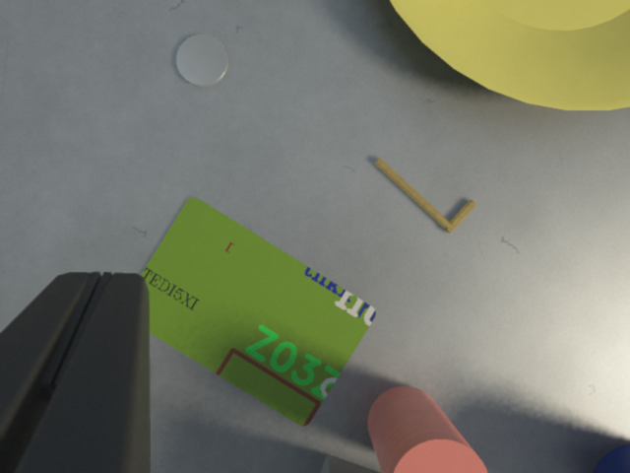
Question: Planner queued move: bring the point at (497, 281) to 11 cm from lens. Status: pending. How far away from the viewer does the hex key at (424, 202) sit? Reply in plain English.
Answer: About 18.8 cm from the camera.

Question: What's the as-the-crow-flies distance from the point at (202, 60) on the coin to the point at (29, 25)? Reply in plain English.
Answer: My estimate is 6.9 cm.

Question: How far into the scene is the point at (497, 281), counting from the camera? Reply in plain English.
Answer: Roughly 19.1 cm from the viewpoint.

